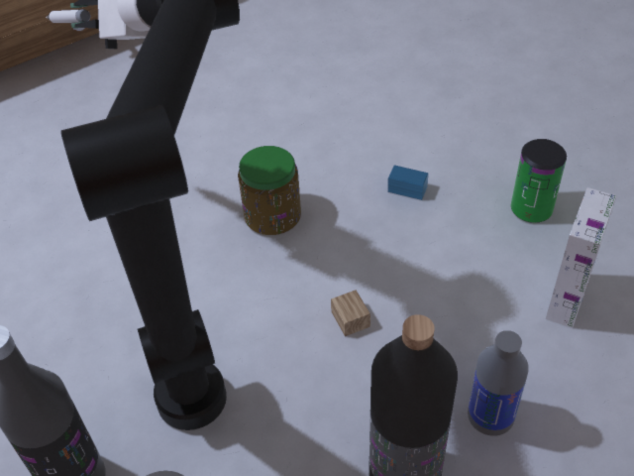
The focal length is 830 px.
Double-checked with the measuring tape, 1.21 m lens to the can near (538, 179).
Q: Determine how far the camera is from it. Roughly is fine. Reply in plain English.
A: 1.21 m, going by the figure you gave.
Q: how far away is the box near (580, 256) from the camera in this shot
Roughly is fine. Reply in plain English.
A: It's 1.05 m away.
